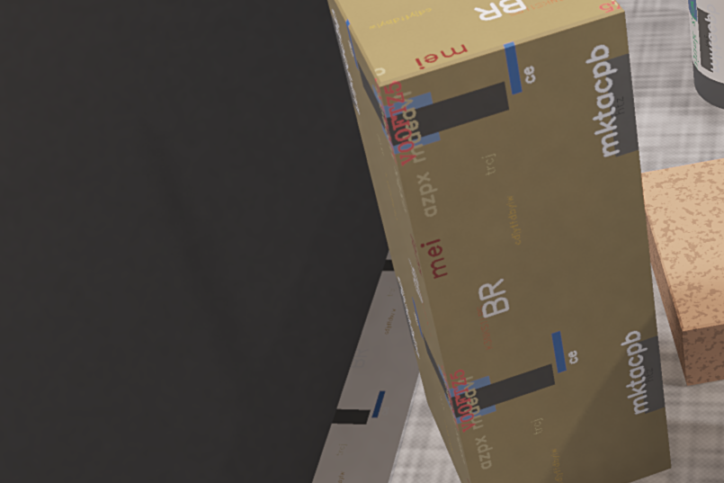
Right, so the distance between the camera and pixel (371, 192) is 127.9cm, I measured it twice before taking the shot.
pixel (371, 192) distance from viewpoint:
127.9cm
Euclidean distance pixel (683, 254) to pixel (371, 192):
83.6cm
